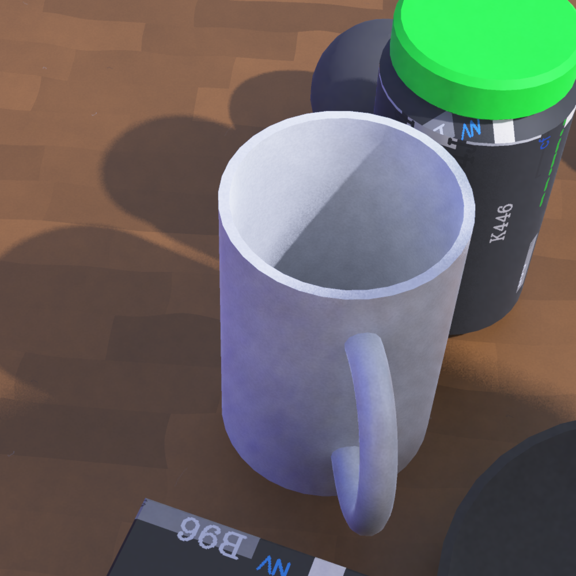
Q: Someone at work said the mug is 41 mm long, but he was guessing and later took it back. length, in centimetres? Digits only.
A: 12.1
